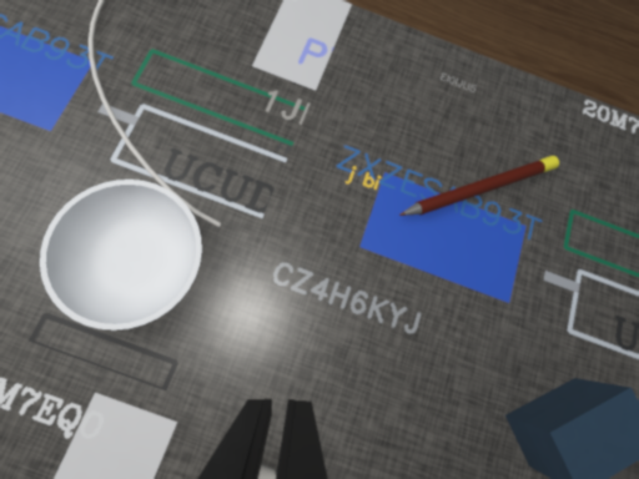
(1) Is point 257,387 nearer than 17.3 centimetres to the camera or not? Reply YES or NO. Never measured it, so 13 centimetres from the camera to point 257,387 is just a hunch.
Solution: NO.
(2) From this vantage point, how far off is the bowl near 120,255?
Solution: 23.1 centimetres.
